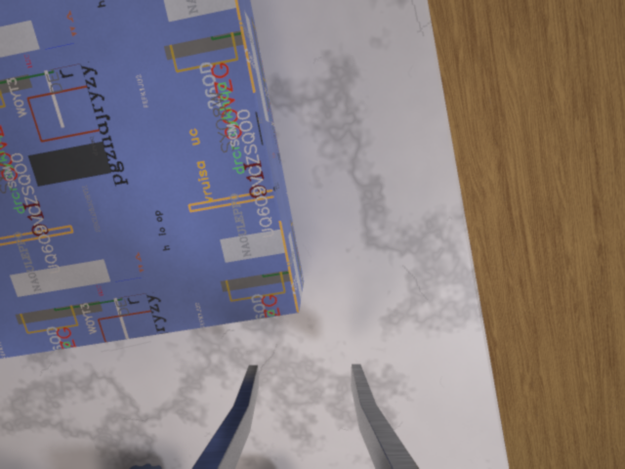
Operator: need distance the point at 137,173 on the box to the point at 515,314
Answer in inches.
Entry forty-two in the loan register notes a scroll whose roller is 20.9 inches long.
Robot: ~35.9 inches
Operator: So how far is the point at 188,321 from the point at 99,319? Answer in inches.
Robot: It comes to 1.5 inches.
